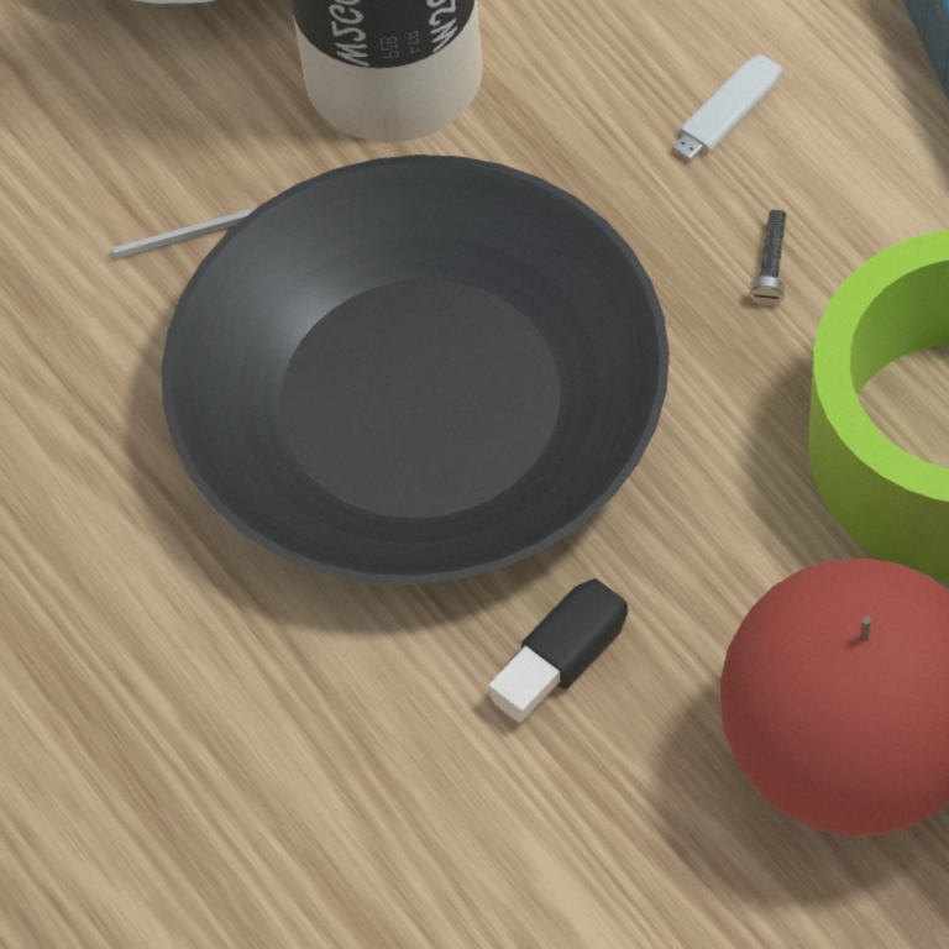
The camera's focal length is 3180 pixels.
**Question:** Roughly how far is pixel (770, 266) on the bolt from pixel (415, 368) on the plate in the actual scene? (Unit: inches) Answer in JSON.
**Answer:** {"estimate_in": 4.6}

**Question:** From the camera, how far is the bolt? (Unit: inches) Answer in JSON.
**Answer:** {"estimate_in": 40}

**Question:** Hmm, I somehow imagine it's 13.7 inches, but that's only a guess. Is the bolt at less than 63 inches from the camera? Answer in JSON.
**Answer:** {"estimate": true}

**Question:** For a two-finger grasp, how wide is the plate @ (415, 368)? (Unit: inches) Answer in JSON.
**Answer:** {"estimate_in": 6.2}

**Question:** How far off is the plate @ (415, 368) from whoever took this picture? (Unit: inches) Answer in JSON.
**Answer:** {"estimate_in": 39.6}

